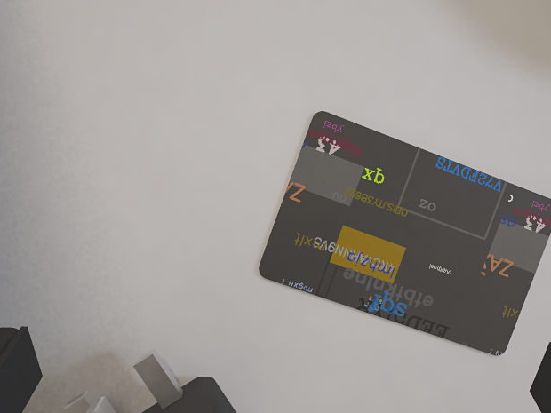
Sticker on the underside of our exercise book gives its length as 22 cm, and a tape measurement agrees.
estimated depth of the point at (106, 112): 14 cm.
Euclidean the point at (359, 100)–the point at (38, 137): 9 cm.
